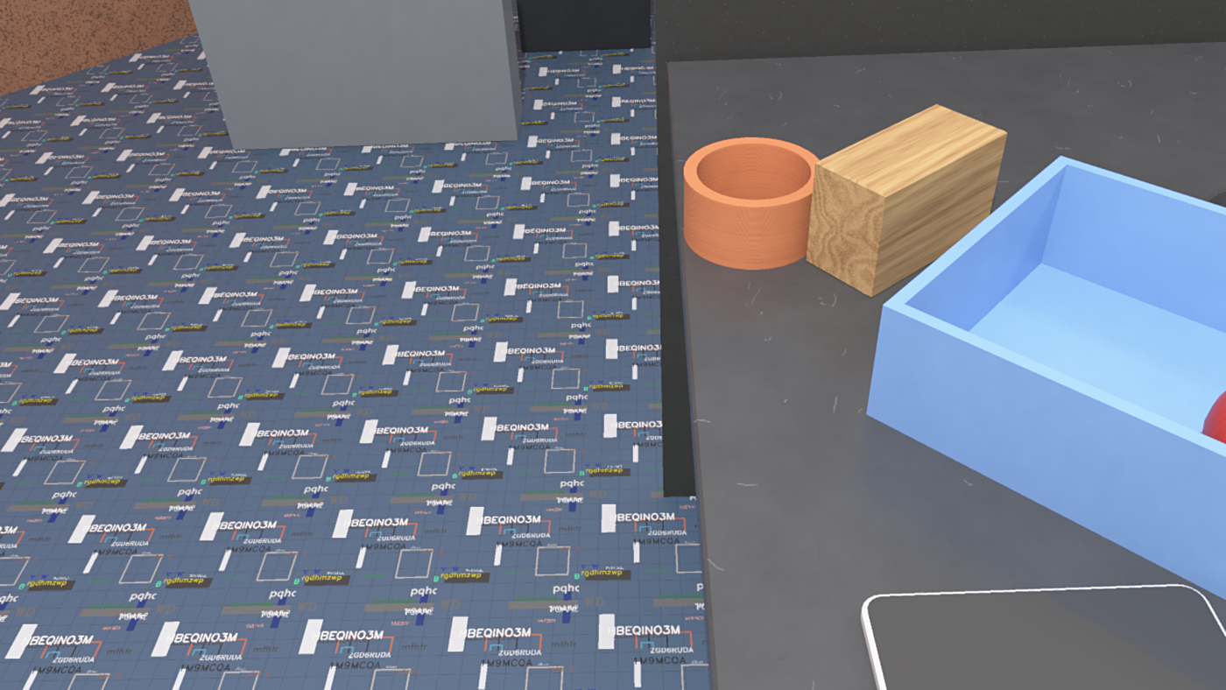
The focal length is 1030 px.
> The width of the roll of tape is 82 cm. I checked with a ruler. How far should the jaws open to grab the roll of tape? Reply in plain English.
About 82 millimeters, going by the photo. Is 82 cm a typo?
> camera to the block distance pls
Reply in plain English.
613 millimeters or so.
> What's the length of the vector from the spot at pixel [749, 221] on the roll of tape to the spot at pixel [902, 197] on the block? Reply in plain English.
Roughly 96 millimeters in a straight line.
